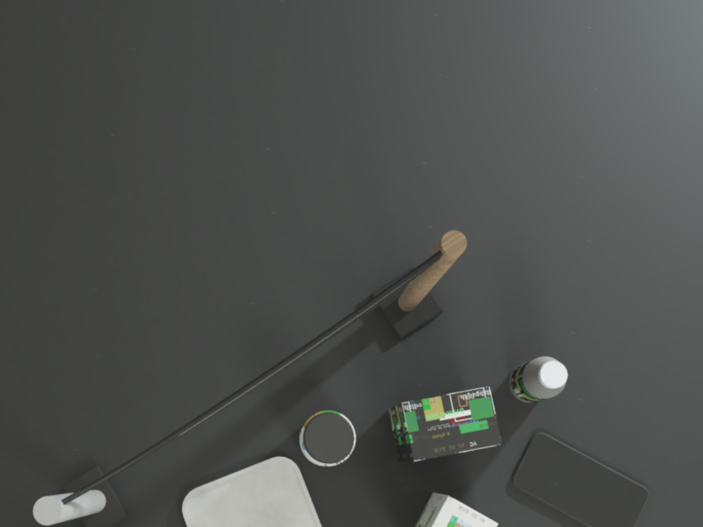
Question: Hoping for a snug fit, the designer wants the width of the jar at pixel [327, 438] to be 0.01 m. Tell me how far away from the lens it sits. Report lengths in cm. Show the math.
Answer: Actual span: about 6.3 cm
Edges: (299, 438), (355, 438)
Span in pixels = 355 - 299 = 56 px
Focal length: about 1220 px
Depth = focal length * actual span / span in pixels = 1220 * 6.3 / 56 = 137.2 cm
